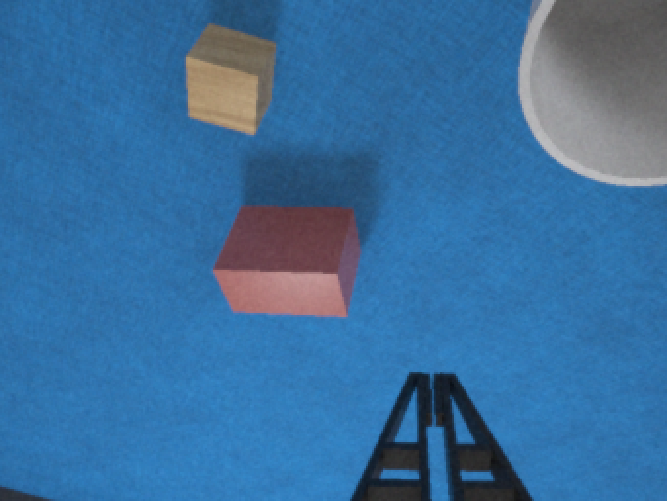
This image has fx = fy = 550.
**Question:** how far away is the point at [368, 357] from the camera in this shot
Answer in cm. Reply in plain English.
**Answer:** Seen from the camera, the point at [368, 357] lies at a depth of 43.2 centimetres.

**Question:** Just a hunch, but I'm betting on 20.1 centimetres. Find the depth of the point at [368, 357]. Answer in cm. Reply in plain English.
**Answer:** In camera coordinates, the point at [368, 357] has a depth of 43.2 centimetres.

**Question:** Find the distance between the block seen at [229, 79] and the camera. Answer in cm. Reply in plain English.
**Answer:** The range from the camera to the block seen at [229, 79] is 24.1 centimetres.

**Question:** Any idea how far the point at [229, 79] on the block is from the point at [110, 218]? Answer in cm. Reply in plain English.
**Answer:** The vector from the point at [229, 79] on the block to the point at [110, 218] has a length of 16.8 centimetres.

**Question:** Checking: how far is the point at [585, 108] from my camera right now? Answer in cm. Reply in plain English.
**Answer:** The depth of the point at [585, 108] is 18.4 centimetres.

